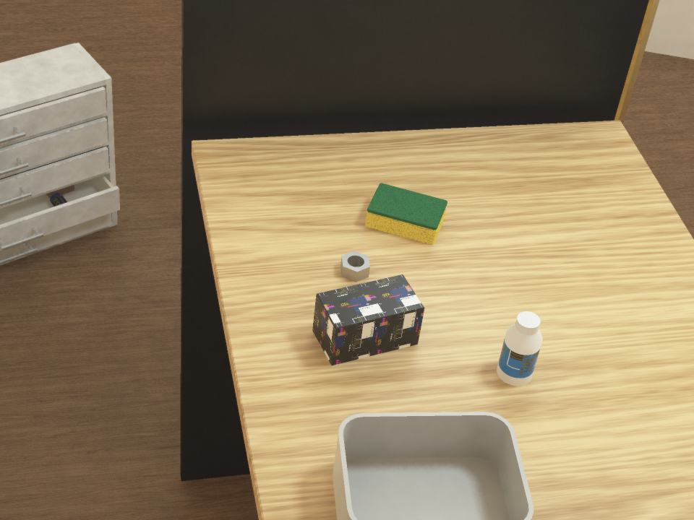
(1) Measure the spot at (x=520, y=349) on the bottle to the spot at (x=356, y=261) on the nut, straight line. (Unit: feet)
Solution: 1ft
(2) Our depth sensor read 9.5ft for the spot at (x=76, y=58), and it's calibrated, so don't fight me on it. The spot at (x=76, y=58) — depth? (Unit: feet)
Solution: 9.5ft
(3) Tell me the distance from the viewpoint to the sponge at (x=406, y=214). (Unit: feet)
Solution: 5.9ft
